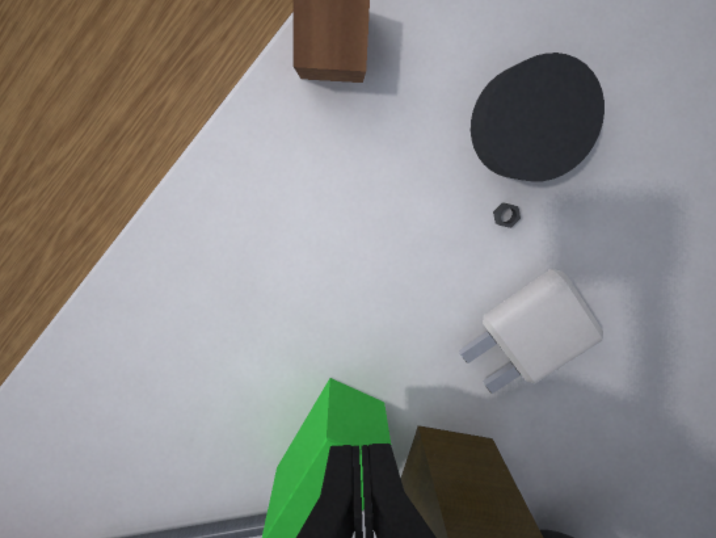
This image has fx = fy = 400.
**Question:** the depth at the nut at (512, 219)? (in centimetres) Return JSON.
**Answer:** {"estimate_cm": 17.7}

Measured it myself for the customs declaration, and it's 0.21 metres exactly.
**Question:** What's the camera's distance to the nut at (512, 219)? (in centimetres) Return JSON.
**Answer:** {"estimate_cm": 21}

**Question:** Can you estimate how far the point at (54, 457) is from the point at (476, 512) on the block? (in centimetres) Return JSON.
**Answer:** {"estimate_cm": 25.7}

